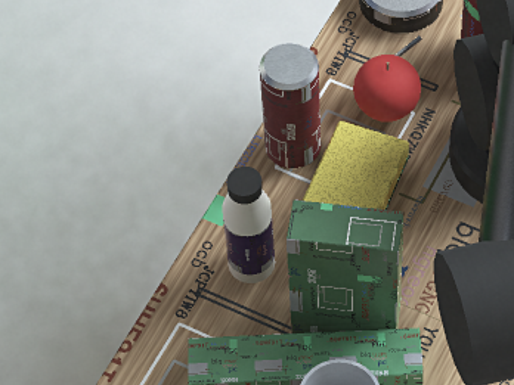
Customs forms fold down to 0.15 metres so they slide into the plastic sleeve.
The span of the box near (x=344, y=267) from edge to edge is 0.09 metres.
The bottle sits 1.54 metres from the camera.
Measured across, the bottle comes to 0.04 metres.
